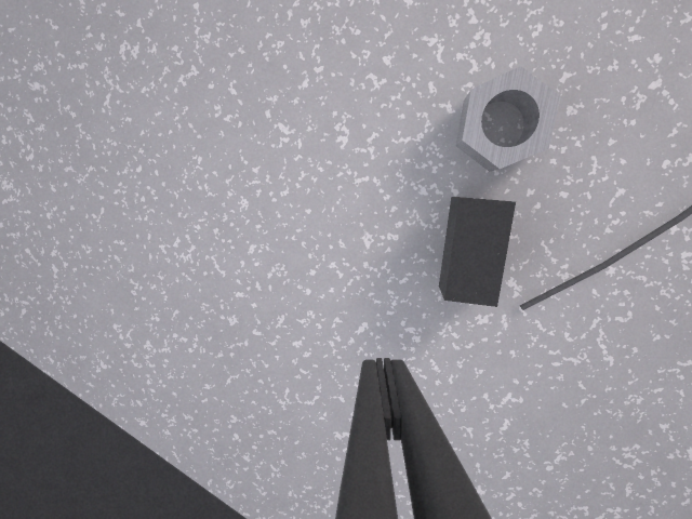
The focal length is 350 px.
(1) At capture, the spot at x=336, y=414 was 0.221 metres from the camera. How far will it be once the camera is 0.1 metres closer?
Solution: That would be 0.121 metres.
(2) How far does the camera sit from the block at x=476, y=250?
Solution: The block at x=476, y=250 has a depth from the camera of 0.163 metres.
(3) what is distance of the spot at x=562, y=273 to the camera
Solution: In camera coordinates, the spot at x=562, y=273 has a depth of 0.184 metres.
